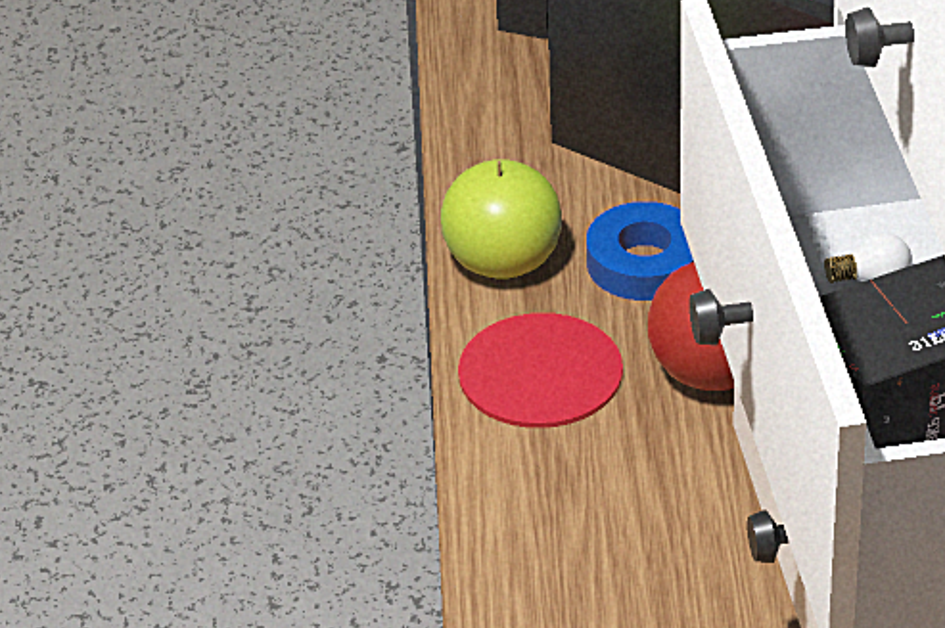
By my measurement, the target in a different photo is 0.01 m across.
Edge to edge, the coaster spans 0.09 m.
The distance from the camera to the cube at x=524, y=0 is 2.08 m.
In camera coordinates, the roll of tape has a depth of 1.93 m.
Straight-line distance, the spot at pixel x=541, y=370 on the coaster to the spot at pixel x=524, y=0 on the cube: 0.33 m.
